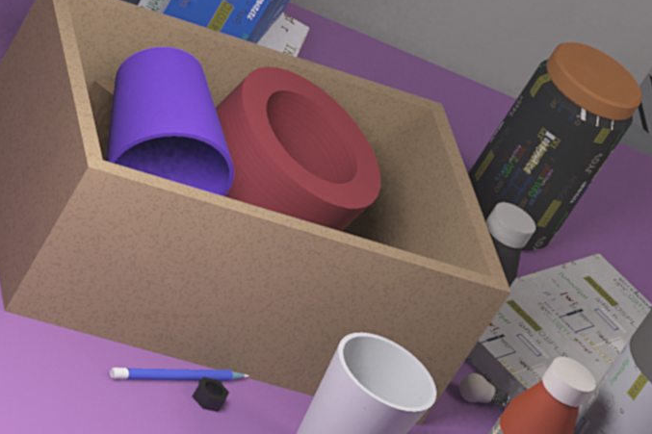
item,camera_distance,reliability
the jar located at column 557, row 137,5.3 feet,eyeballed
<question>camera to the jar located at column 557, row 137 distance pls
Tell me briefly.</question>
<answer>It's 7.4 feet away.</answer>
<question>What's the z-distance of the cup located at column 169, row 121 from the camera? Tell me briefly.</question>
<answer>I'd estimate 6.4 feet.</answer>
